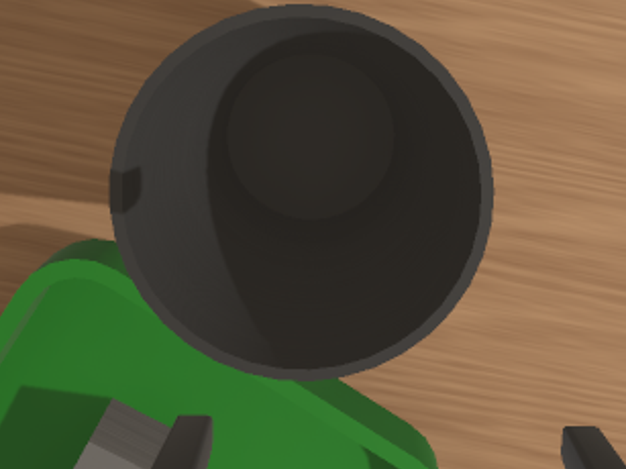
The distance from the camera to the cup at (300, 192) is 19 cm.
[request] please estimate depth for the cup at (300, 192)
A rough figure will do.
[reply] 19 cm
